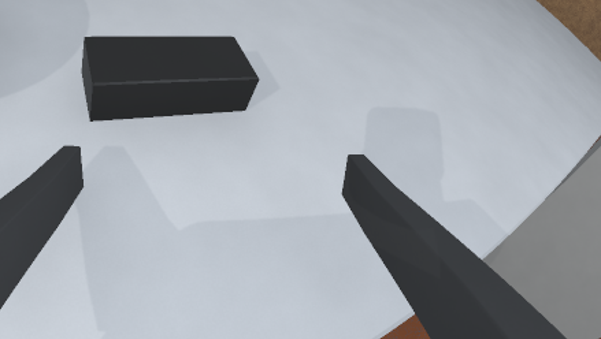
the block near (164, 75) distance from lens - 16.2 centimetres
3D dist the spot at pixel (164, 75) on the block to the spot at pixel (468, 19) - 42.5 centimetres
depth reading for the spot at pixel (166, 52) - 17.1 centimetres
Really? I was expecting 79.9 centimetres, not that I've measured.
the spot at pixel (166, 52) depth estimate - 17.1 centimetres
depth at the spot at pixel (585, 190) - 82.3 centimetres
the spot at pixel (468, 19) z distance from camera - 46.3 centimetres
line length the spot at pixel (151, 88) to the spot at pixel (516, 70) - 40.9 centimetres
